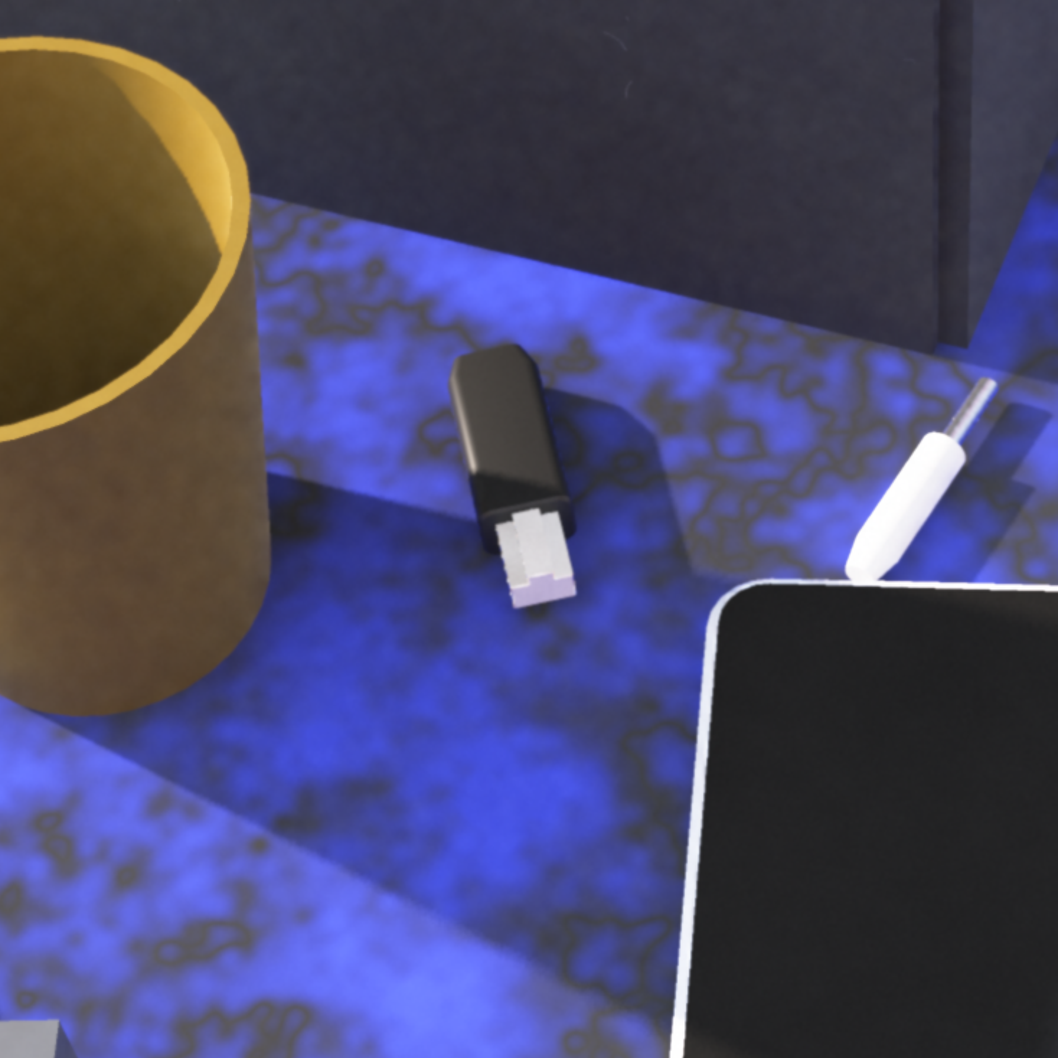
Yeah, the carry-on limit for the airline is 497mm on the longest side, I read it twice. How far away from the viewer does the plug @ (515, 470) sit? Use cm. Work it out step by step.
Real span ≈ 1.8 cm
Edge pixels: (470, 485), (563, 464)
Span in the image = sqrt((563 - 470)^2 + (485 - 464)^2) = 95 px
Focal length ≈ 3040 px
Depth = focal length * real span / span in the image = 3040 * 1.8 / 95 = 57.6 cm
